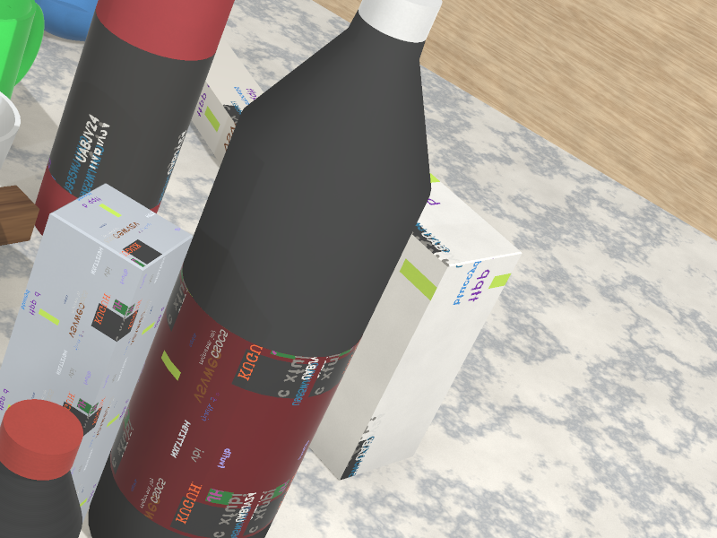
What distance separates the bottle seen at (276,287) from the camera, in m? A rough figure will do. 0.56 m
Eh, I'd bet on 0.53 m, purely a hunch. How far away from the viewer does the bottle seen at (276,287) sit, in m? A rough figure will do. 0.56 m
